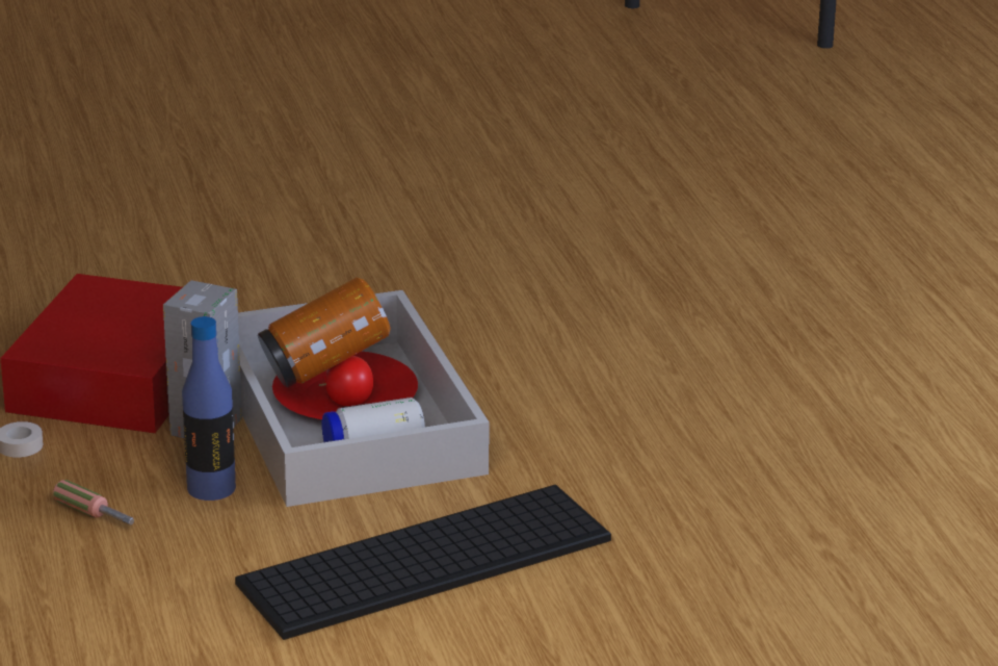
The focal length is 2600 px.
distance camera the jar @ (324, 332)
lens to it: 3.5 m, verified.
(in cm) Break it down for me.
Depth: about 350.0 cm (from the question)
No estimate is needed, so the answer is 350.0 cm.
